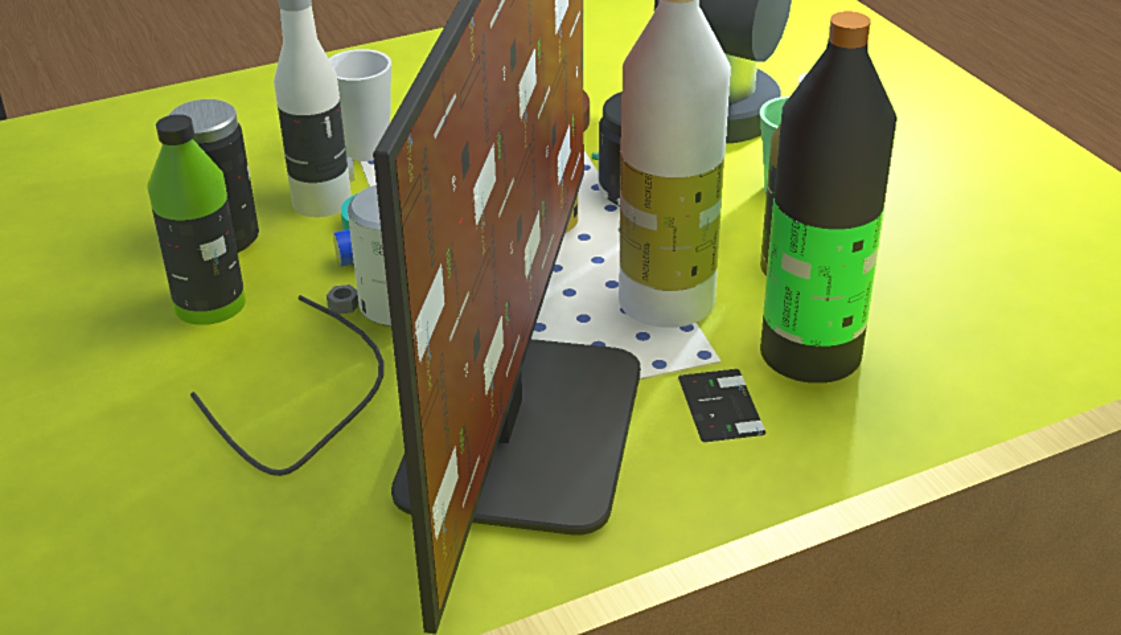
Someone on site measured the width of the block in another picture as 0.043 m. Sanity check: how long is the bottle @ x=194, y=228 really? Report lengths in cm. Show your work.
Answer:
Depth ≈ 122.1 cm
Endpoints: (172, 116), (213, 323)
Size in pixels = √((213 − 172)² + (323 − 116)²) = 211 px
Focal length ≈ 1410 px
Physical size = depth × size in pixels ÷ focal length = 122.1 × 211 ÷ 1410 = 18.3 cm
